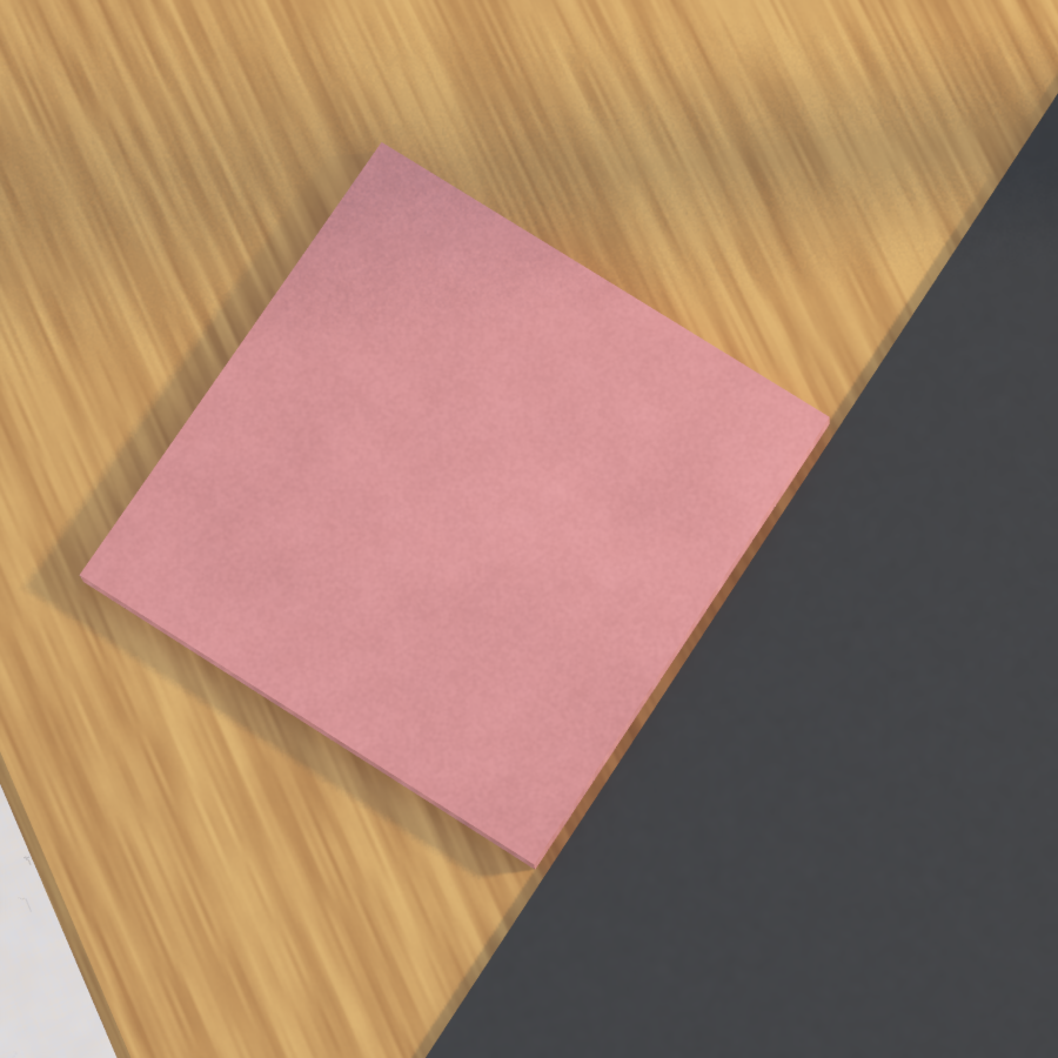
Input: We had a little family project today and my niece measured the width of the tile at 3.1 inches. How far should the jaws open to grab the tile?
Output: 3.1 inches.
